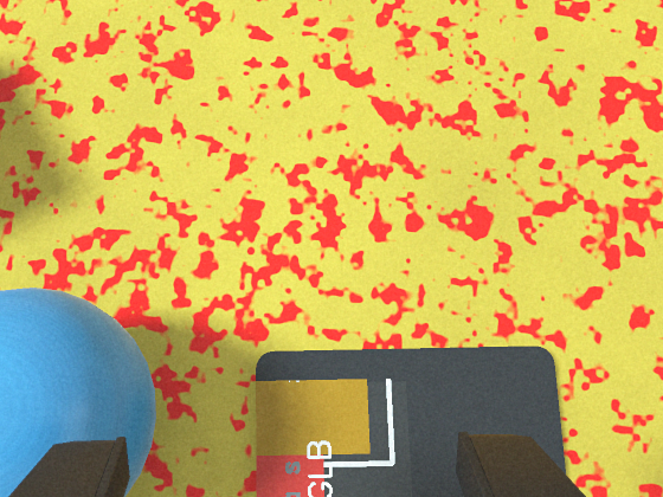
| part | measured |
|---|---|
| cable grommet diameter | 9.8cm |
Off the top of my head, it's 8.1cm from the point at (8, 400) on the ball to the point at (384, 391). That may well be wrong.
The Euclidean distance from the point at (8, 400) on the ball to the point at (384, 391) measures 6.5cm.
